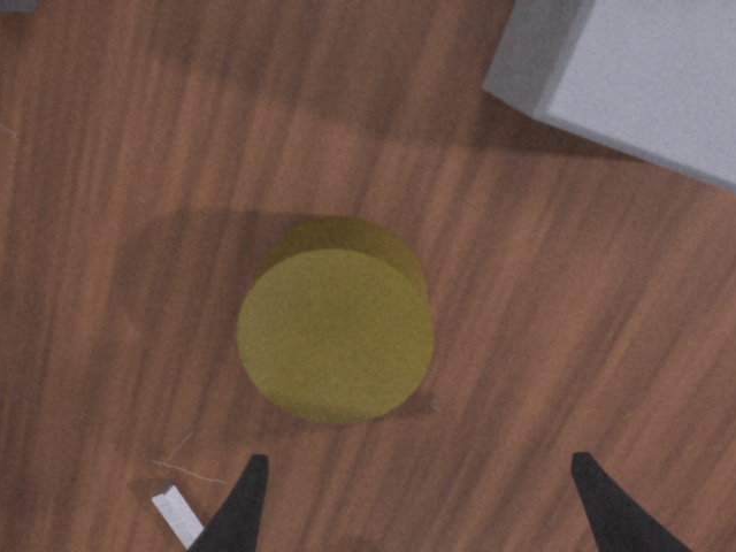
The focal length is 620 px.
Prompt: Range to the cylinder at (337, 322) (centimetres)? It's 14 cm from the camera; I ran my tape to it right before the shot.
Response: 14 cm.

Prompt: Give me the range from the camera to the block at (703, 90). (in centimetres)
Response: 9.1 cm.

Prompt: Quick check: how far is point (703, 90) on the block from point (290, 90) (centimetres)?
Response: 8.9 cm.

